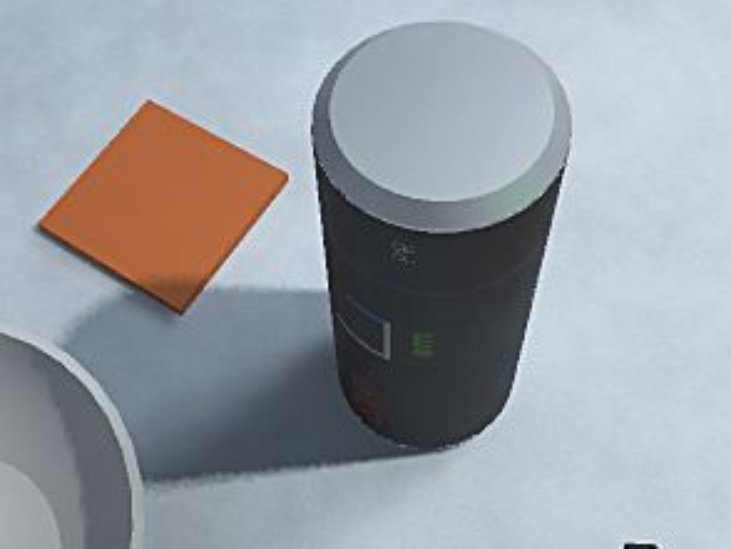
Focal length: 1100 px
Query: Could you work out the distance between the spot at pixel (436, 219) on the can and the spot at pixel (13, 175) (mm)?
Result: 217
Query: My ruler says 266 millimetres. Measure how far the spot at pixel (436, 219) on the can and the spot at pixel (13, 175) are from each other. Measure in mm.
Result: 266
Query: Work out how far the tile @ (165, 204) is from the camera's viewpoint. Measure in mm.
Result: 450
